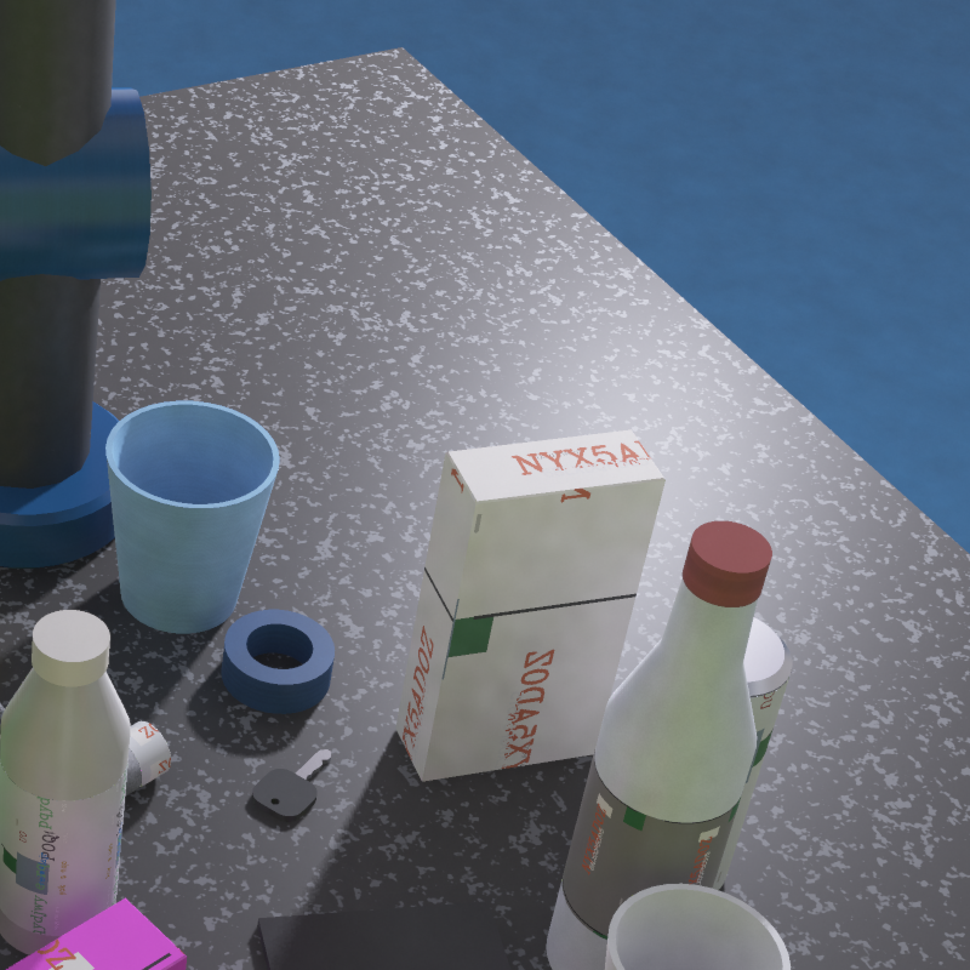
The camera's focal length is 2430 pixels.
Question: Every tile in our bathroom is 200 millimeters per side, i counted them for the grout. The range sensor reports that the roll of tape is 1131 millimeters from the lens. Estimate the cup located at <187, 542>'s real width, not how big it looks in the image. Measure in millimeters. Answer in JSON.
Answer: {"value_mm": 70}

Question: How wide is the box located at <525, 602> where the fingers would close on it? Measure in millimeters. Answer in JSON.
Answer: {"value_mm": 96}

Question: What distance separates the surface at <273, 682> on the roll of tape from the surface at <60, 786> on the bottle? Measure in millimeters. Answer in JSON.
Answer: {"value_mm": 202}

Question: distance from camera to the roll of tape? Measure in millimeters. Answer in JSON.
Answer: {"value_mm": 1131}

